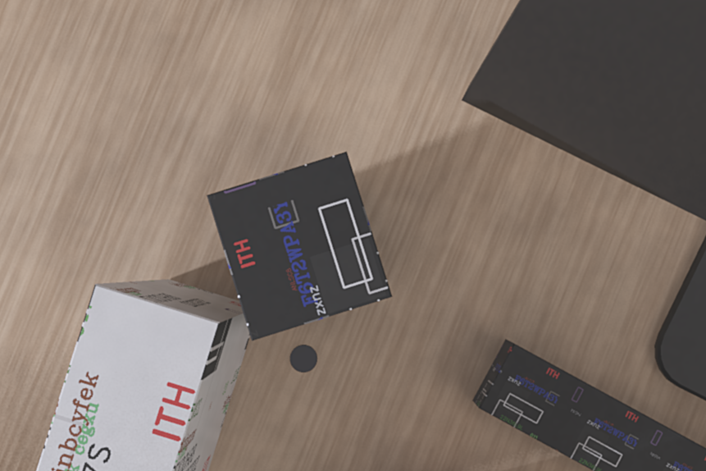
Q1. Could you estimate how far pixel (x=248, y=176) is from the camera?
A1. approx. 72.2 centimetres

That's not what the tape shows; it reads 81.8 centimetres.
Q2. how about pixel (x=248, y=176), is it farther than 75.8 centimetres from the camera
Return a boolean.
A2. true

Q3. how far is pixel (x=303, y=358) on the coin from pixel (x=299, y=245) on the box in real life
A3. approx. 23.7 centimetres

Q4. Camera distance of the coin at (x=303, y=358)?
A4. approx. 81.2 centimetres

